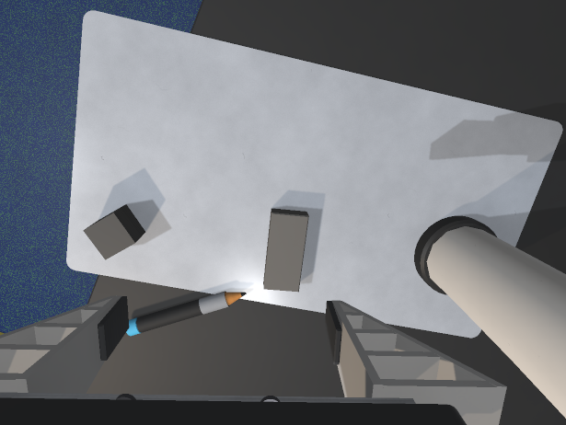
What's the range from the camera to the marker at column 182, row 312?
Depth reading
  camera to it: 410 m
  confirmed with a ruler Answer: About 410 mm, going by the photo. Is 410 m a typo?
